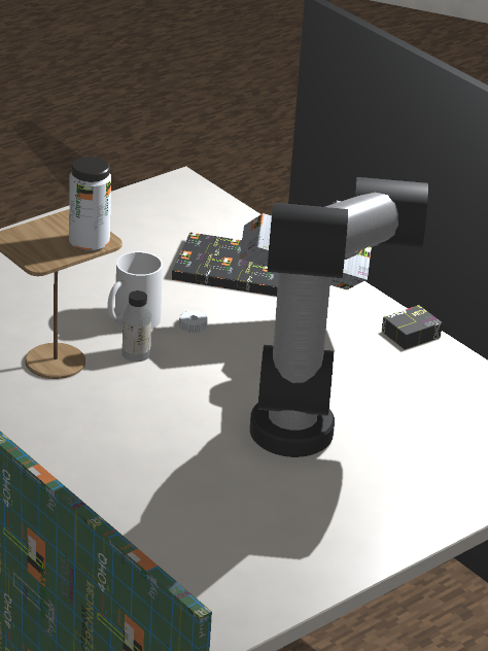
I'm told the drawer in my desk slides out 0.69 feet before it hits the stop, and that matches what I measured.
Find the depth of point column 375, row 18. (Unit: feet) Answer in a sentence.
Point column 375, row 18 has a depth from the camera of 21 feet.
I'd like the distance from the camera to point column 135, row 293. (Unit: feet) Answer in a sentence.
Point column 135, row 293 is at a depth of 10.8 feet.
